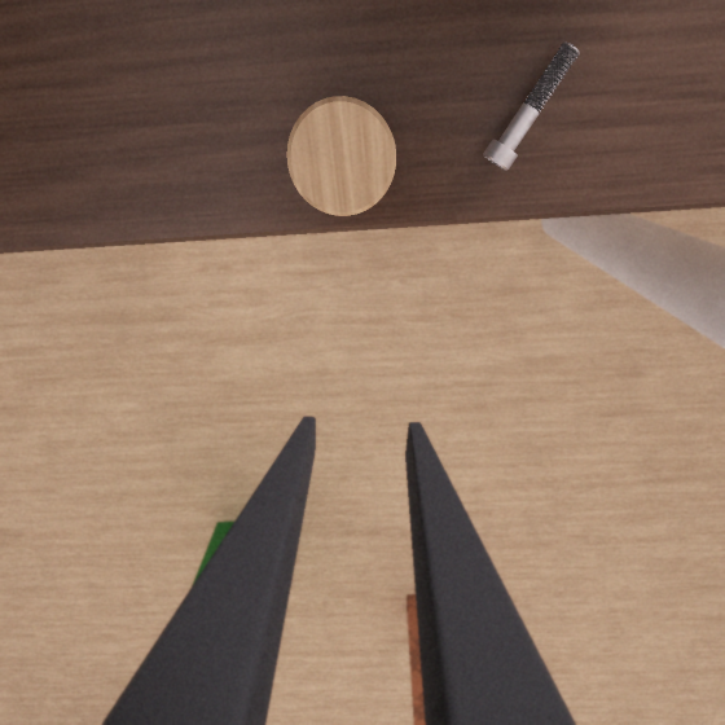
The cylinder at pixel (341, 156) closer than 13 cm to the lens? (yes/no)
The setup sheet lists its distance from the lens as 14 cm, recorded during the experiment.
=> no
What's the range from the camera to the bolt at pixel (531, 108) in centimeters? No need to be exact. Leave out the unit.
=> 15
